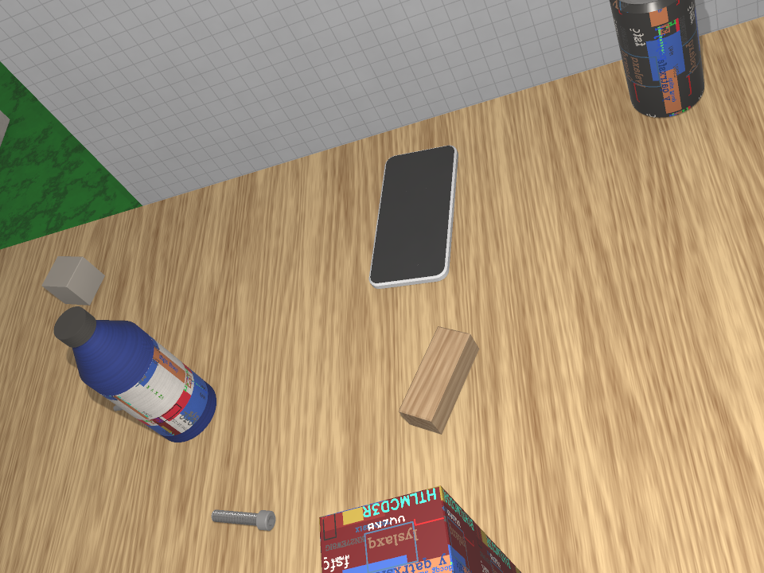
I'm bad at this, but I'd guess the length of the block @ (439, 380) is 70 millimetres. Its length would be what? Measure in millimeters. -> approx. 83 millimetres
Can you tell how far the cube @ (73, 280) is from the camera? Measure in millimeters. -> approx. 885 millimetres
